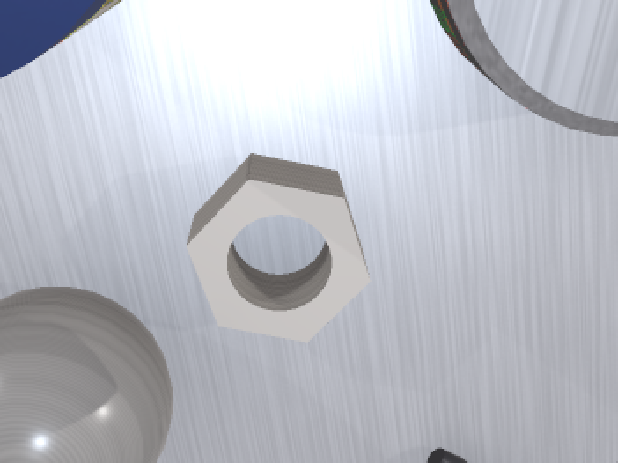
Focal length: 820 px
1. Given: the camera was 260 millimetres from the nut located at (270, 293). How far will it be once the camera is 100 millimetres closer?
160 millimetres
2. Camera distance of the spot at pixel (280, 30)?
243 millimetres
